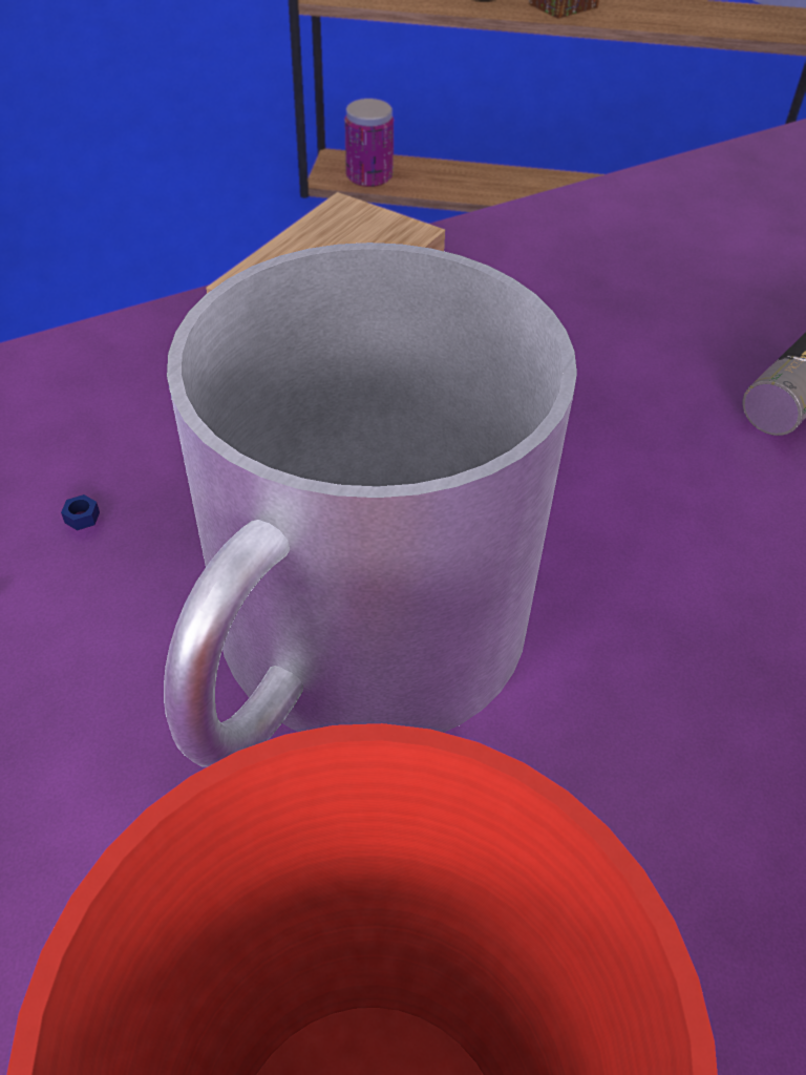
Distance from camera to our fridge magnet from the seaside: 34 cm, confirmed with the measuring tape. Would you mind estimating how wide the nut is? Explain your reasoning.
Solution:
Distance from the camera ≈ 29.6 cm
Opposite edges: (63, 517), (97, 507)
Apparent span = sqrt((97 - 63)^2 + (517 - 507)^2) = 35 px
Focal length ≈ 960 px
Physical span = distance from the camera * apparent span / focal length = 29.6 * 35 / 960 = 1.1 cm
